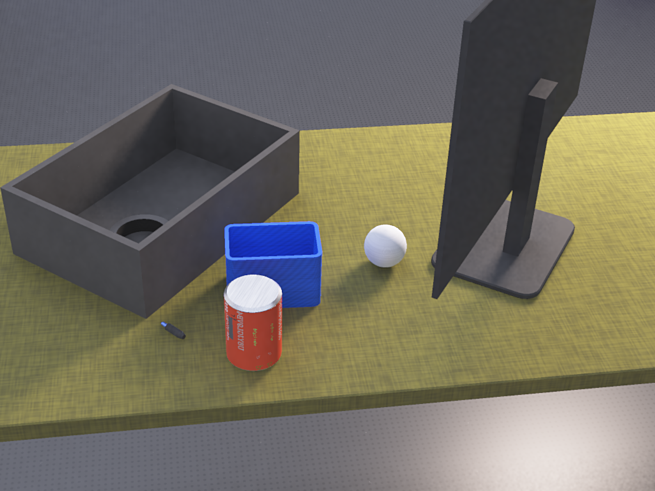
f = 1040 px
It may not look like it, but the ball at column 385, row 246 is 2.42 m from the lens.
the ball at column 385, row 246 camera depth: 2.42 m
